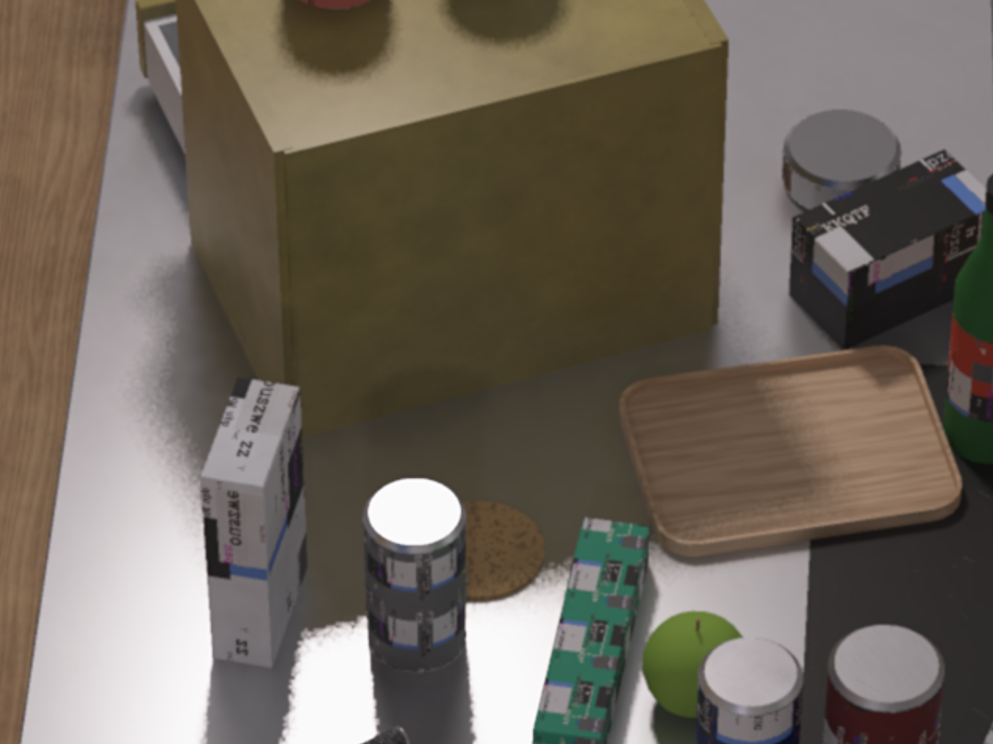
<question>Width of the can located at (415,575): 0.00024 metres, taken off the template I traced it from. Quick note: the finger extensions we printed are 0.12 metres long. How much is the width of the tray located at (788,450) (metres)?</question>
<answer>about 0.21 metres</answer>
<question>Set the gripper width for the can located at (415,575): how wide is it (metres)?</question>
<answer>It looks closer to 0.06 metres, so I'd double-check that 0.00024 metres.</answer>
